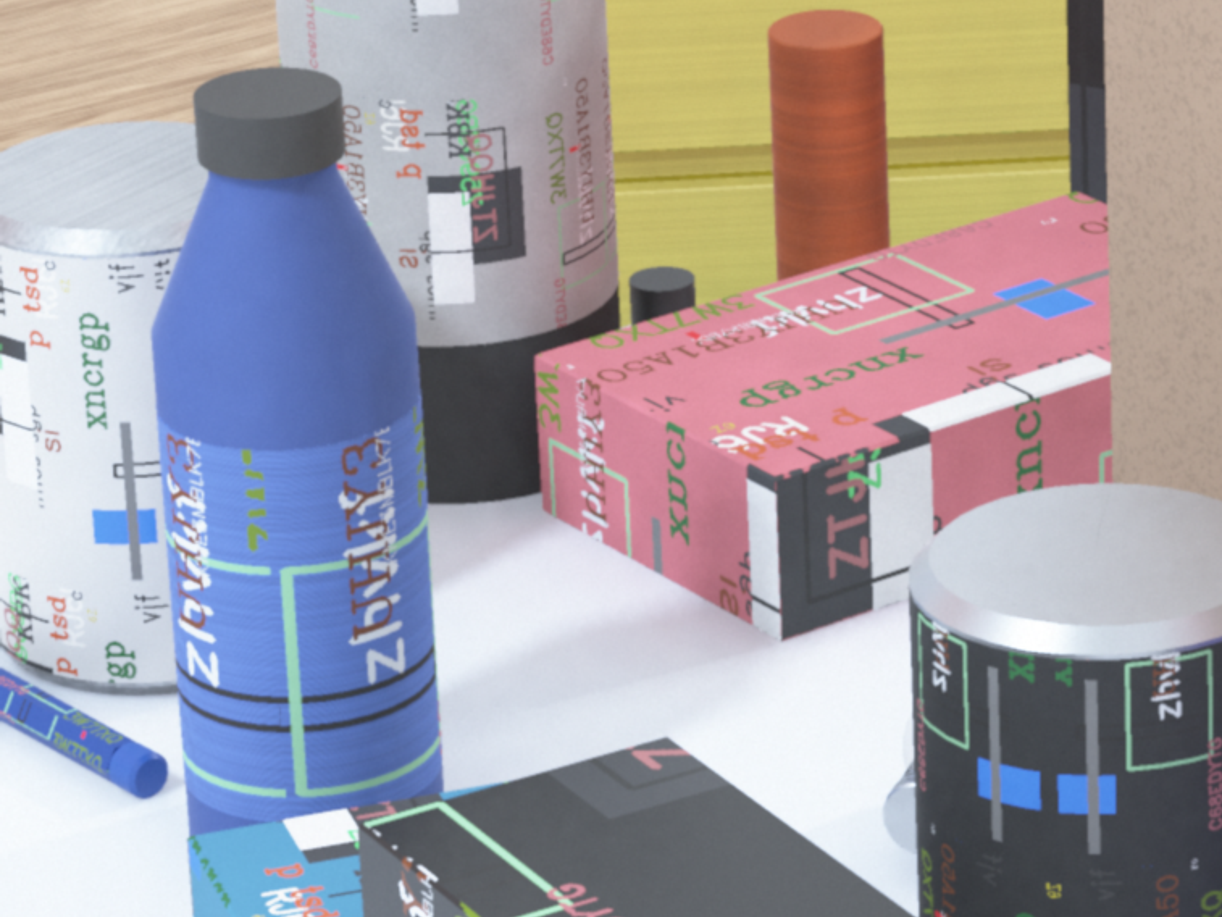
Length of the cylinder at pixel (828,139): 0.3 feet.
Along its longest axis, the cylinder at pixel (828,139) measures 0.3 feet.
